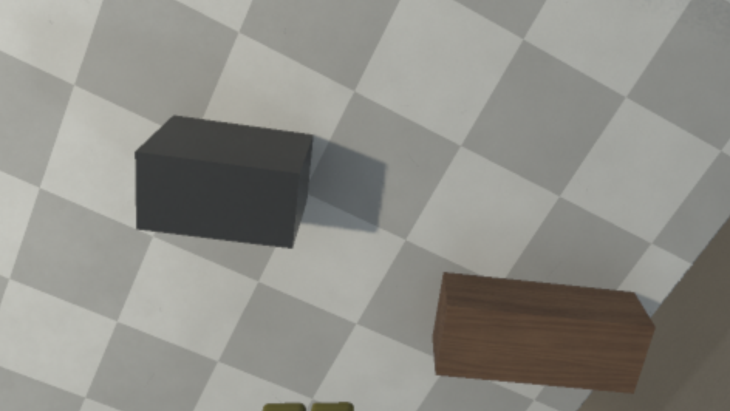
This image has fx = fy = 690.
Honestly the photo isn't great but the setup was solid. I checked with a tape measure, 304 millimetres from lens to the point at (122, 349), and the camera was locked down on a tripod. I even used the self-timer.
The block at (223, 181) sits 226 millimetres from the camera.
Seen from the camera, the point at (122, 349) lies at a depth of 304 millimetres.
